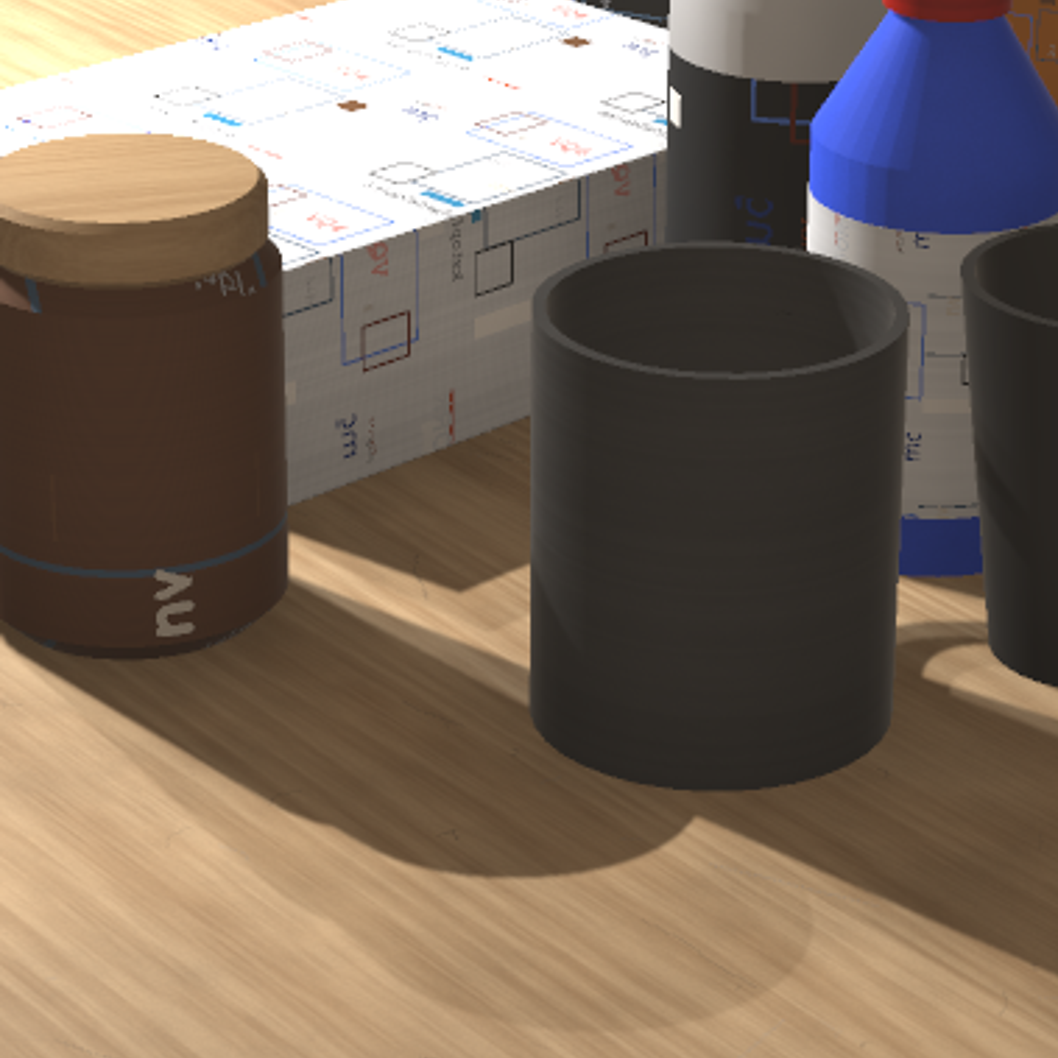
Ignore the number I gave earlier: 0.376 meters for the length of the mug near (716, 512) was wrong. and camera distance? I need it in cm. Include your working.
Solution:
Physical size ≈ 12.1 cm
Opposite edges: (720, 244), (720, 791)
Size in pixels = 791 − 244 = 547 px
Focal length ≈ 4010 px
Distance from the camera = focal length × physical size ÷ size in pixels = 4010 × 12.1 ÷ 547 = 88.7 cm
